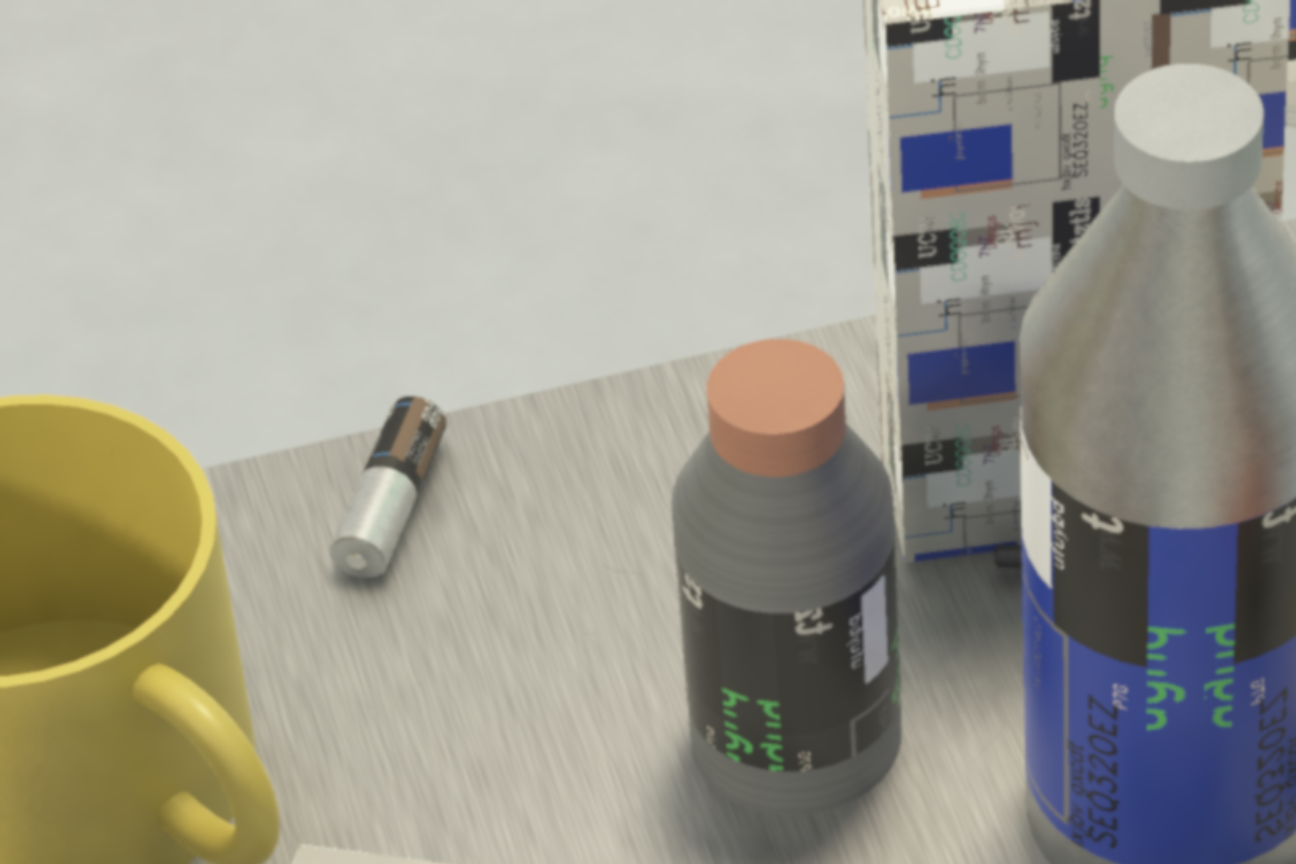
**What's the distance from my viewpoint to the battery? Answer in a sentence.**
Along the camera's viewing axis, the battery is 1250 mm out.

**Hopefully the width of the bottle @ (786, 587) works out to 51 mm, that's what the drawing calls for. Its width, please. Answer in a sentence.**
The span of the bottle @ (786, 587) from edge to edge is 49 mm.

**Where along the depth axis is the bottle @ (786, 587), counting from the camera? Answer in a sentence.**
Measured from the camera, the bottle @ (786, 587) is 1140 mm away.

